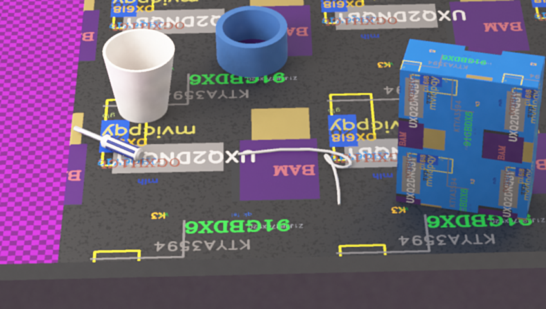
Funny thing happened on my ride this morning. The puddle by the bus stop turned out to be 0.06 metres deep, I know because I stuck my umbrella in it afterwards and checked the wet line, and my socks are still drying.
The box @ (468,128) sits 2.22 metres from the camera.
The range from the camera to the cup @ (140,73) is 2.38 metres.
